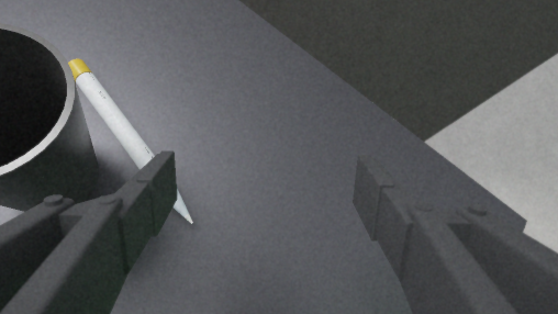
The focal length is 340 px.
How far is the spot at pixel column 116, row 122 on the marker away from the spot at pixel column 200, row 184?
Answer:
2.8 inches
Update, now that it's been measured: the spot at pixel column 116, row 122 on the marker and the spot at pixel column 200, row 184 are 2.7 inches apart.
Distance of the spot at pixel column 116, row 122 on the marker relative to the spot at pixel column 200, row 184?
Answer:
2.7 inches
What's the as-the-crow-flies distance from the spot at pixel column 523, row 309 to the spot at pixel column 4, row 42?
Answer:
8.1 inches
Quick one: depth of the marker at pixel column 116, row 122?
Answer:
8.7 inches
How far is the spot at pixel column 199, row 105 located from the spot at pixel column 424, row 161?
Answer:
7.3 inches
